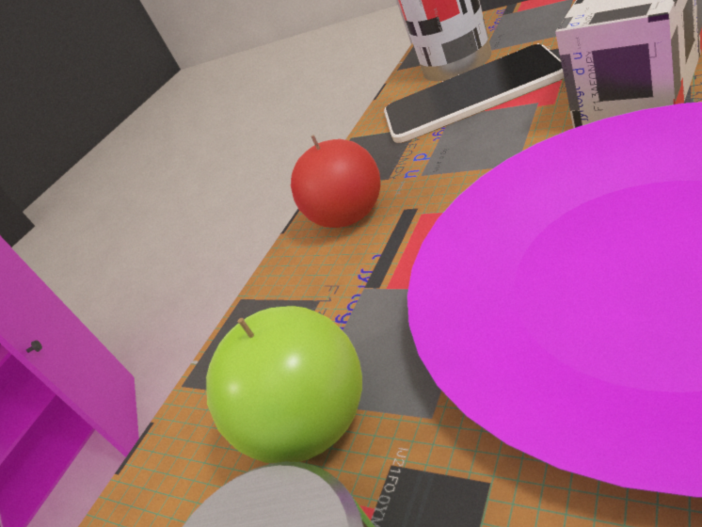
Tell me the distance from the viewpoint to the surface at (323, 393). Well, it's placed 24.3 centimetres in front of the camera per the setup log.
24.3 centimetres
